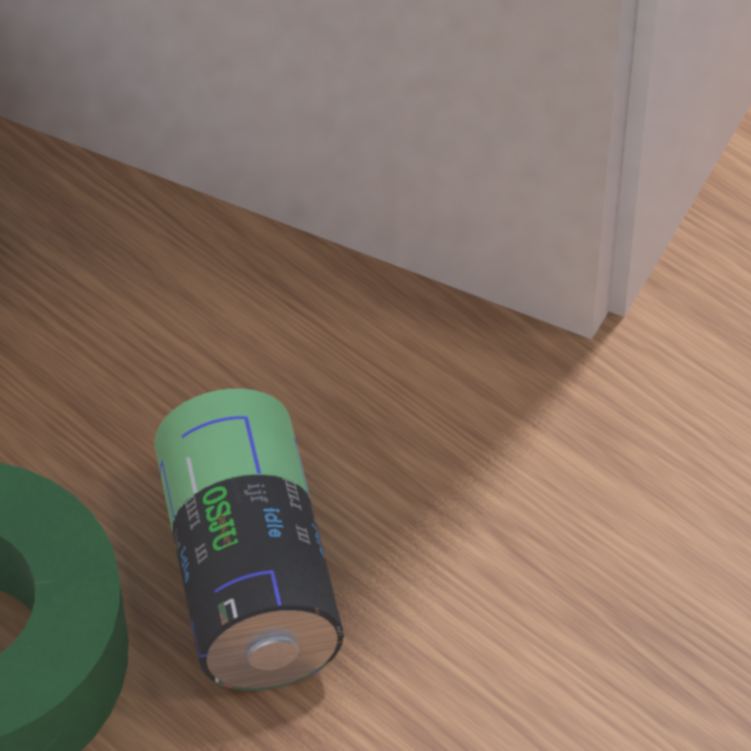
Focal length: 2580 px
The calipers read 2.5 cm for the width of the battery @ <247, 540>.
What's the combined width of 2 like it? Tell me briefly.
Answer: That comes to 5 cm.
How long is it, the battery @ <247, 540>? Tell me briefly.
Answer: 5.5 cm end to end.
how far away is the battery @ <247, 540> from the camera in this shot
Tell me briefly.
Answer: The camera is 44.8 cm from the battery @ <247, 540>.
